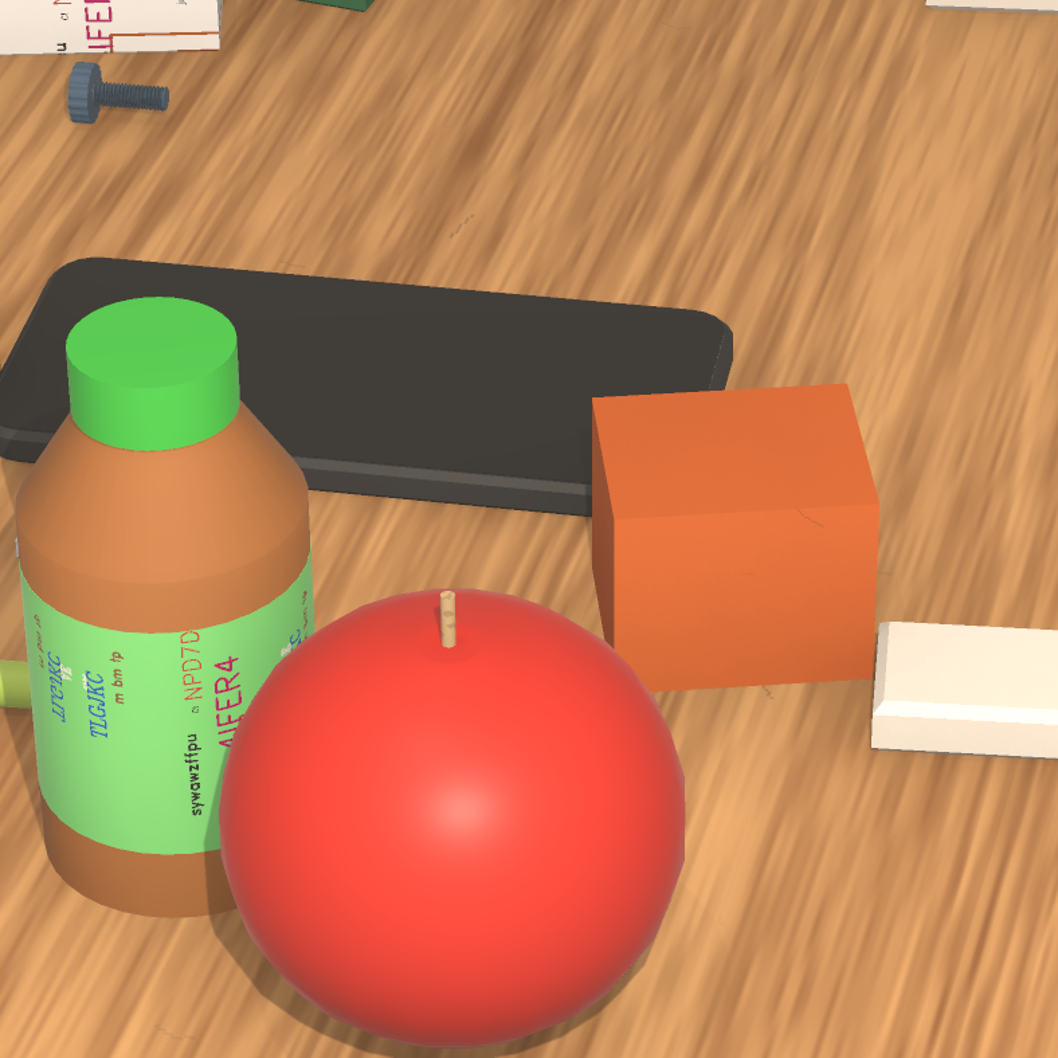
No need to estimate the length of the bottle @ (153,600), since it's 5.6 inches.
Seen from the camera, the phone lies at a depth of 47.3 inches.
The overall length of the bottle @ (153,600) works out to 5.6 inches.
